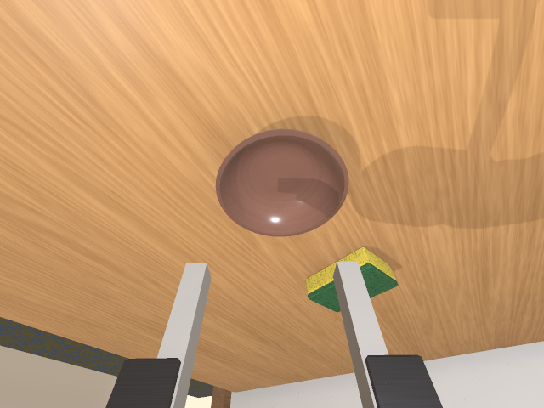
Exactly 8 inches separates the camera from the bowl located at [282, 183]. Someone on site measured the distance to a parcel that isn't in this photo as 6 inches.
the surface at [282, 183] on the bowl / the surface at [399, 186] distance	4 inches.
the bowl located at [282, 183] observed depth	8 inches.
